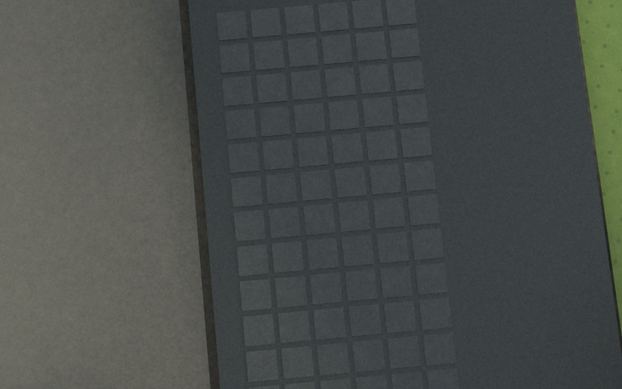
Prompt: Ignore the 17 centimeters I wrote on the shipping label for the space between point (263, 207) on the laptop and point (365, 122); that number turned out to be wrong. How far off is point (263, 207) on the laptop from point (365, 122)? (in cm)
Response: approximately 7.3 centimeters

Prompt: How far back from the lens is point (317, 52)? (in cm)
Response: approximately 79.1 centimeters

